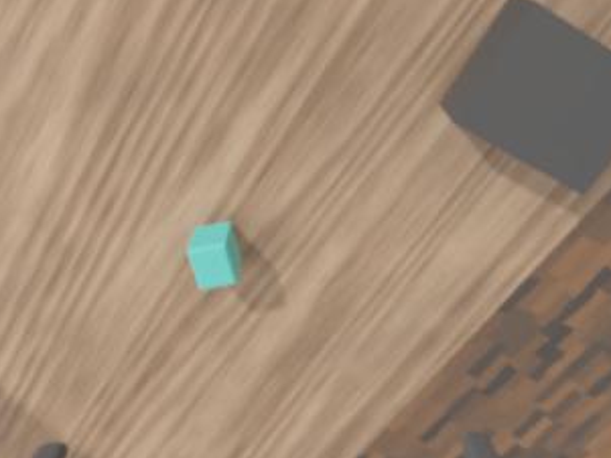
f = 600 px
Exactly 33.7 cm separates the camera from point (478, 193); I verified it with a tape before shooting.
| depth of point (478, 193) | 33.7 cm. |
